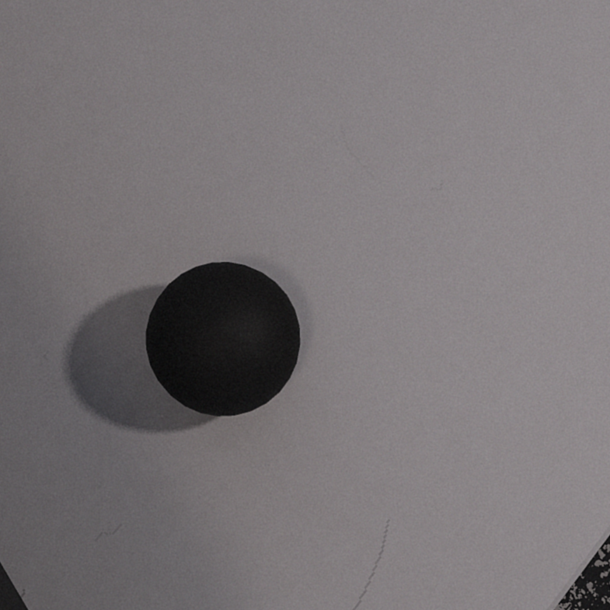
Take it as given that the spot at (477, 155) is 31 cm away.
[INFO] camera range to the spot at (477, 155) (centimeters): 31
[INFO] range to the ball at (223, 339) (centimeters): 25
